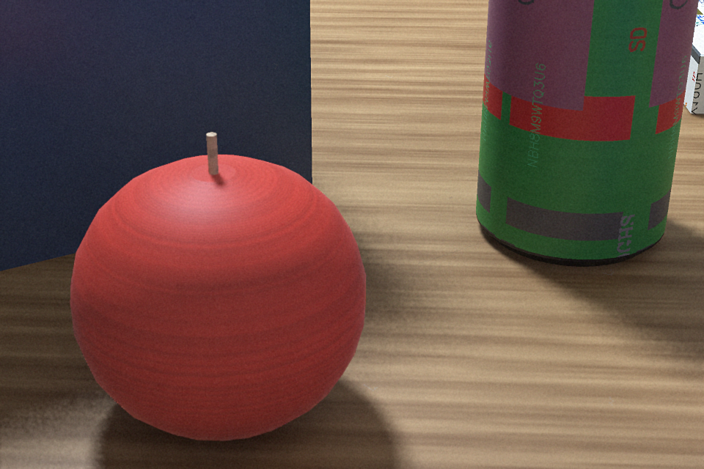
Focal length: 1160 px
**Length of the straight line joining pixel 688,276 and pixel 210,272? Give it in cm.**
~18.5 centimeters.

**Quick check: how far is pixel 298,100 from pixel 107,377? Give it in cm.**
~16.3 centimeters.

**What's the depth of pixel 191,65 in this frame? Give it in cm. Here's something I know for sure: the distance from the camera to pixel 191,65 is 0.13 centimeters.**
About 38.7 centimeters, going by the photo. Is 0.13 centimeters a typo?

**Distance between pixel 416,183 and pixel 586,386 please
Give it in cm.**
~14 centimeters.

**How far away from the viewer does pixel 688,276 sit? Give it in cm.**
~38.2 centimeters.

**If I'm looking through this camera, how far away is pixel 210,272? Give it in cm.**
~26.5 centimeters.

